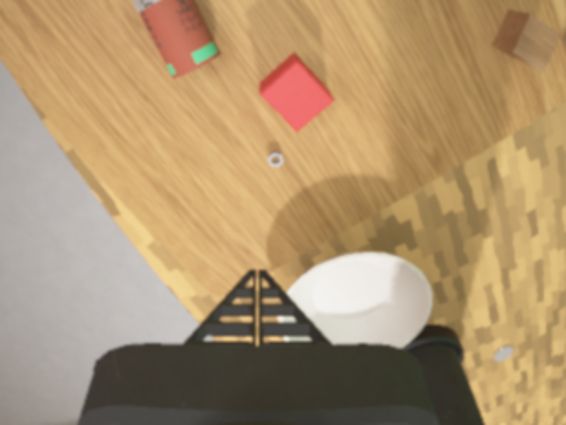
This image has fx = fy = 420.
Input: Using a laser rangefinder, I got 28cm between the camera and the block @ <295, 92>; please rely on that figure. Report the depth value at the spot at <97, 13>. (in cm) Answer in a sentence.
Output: Along the camera's viewing axis, the spot at <97, 13> is 28cm out.
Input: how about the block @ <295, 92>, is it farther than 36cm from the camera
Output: Nope
